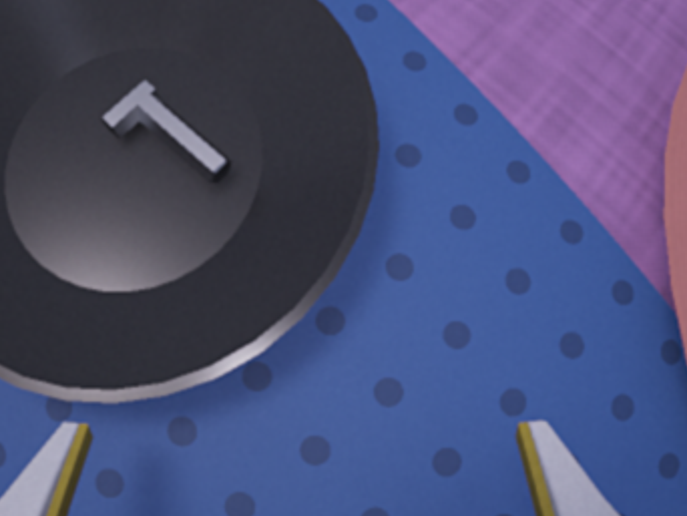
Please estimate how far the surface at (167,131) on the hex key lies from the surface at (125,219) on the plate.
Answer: Estimated: 2.9 cm.
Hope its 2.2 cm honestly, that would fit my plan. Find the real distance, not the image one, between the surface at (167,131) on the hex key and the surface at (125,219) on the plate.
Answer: Just about 2.9 cm.
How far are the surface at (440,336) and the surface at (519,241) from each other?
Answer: Straight line: 4 cm.
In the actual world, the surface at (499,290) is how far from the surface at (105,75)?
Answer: That's roughly 14.4 cm.
